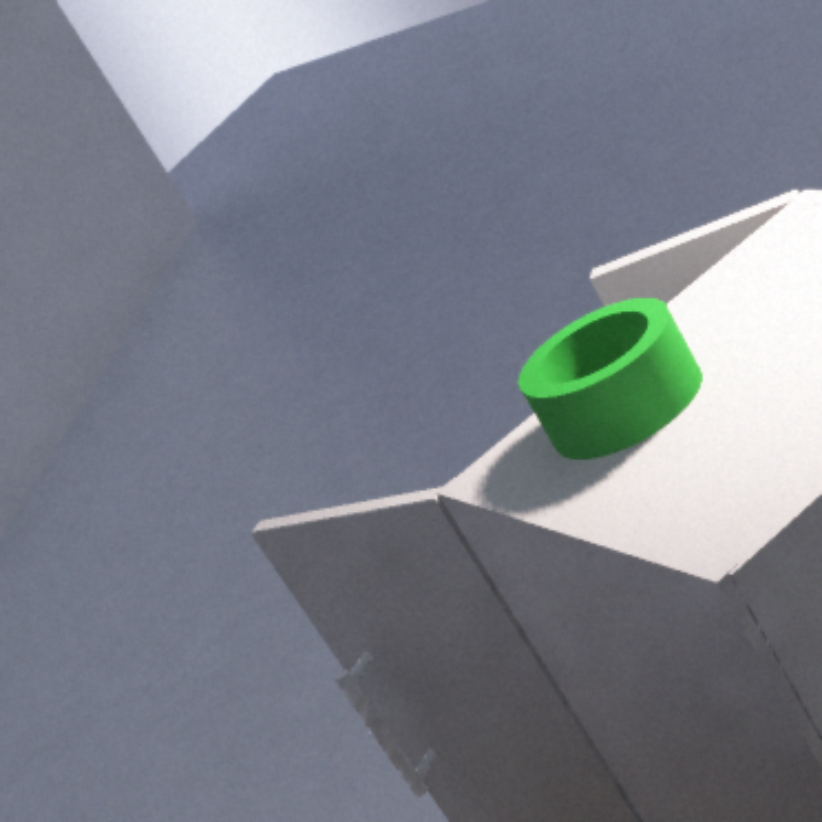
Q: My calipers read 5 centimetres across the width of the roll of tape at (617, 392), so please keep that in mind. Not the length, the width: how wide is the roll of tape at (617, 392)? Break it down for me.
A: Physical span = 5.0 cm (your figure)
So the width is 5.0 cm.
